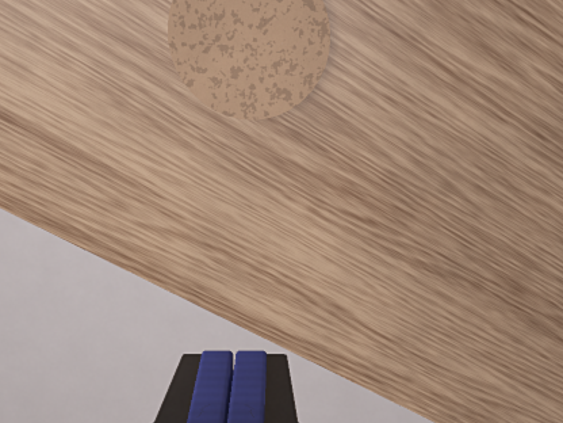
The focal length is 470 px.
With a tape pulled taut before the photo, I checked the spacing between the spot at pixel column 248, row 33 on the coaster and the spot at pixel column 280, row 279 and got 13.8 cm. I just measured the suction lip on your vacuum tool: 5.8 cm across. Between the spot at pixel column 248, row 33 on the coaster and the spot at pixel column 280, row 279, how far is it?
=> 13.8 cm
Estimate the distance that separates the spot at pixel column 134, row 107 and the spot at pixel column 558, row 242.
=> 24.3 cm
